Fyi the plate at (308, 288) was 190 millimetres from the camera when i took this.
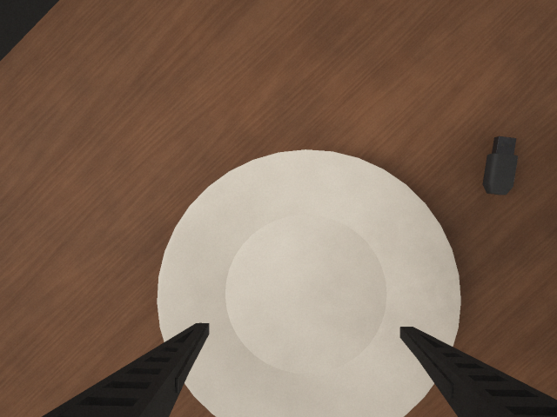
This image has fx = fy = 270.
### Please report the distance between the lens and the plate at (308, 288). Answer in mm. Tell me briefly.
The answer is 190 millimetres.

